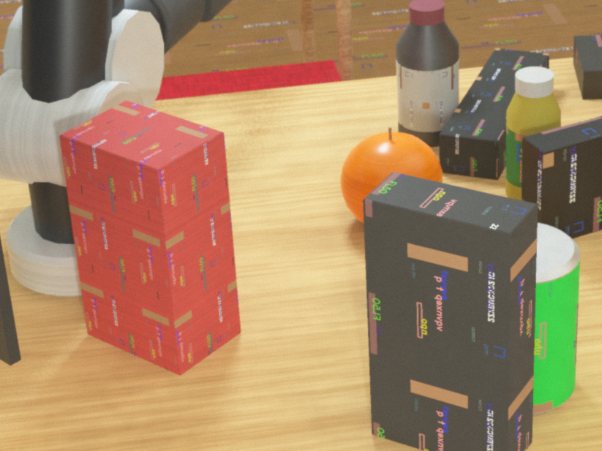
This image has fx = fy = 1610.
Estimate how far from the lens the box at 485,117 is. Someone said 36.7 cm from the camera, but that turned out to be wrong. Maybe 135.9 cm.
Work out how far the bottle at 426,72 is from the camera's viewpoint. I'd estimate 136.1 cm.
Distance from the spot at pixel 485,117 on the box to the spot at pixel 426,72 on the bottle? My estimate is 6.2 cm.
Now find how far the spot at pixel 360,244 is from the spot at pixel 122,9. Somewhere around 25.8 cm.
